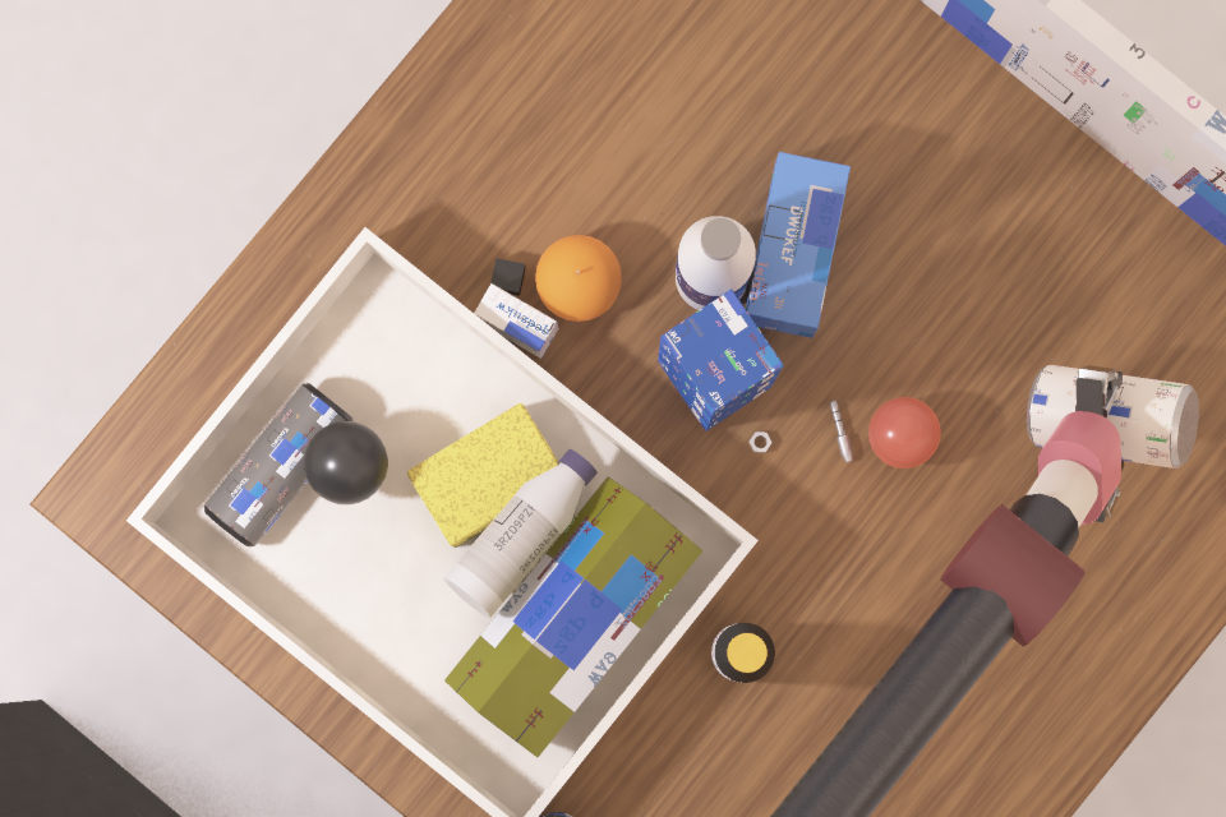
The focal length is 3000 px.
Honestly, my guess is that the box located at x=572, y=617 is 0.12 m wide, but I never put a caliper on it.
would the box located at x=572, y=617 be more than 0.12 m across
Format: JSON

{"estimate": false}

